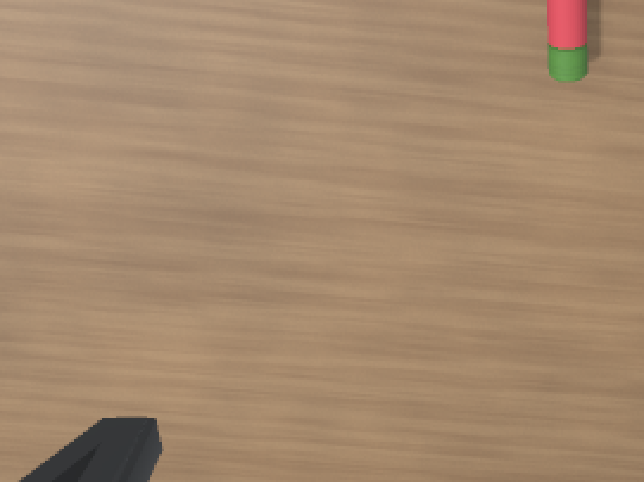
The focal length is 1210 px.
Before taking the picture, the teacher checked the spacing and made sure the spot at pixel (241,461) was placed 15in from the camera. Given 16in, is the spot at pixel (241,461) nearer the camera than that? yes
